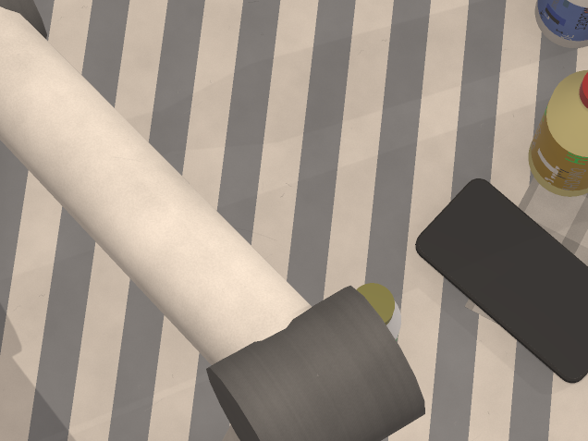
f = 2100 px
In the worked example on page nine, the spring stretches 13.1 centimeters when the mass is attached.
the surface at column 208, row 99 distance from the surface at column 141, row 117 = 5.3 centimeters.
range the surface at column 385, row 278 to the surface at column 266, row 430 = 72.9 centimeters.
